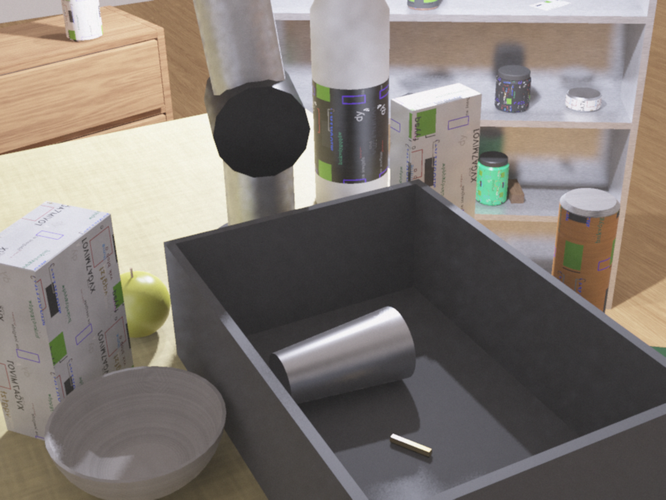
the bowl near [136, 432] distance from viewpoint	79.2 centimeters.
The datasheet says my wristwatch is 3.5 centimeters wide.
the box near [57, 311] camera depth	73.7 centimeters.
